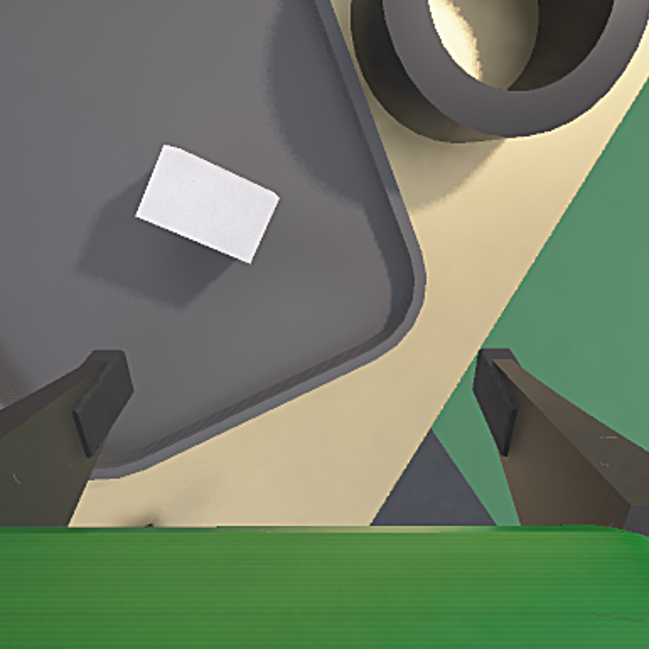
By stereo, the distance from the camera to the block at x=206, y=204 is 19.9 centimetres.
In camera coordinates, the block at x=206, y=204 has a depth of 19.9 centimetres.
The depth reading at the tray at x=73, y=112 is 21.4 centimetres.
